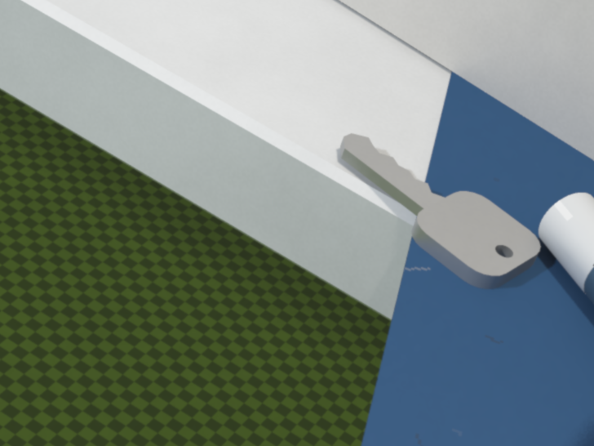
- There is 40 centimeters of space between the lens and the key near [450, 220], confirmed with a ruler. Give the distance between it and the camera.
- 40 centimeters from the camera.
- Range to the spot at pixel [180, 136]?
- Depth: 43 centimeters.
